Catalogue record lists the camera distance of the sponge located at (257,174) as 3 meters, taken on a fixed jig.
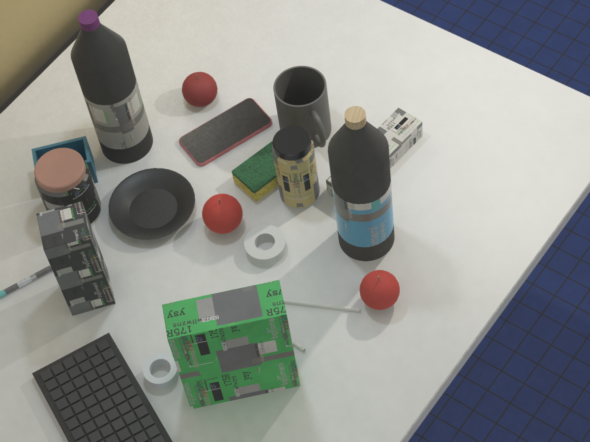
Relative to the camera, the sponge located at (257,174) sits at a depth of 3 meters.
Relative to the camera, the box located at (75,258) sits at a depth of 2.7 meters.
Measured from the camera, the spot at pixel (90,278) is 2.8 meters away.
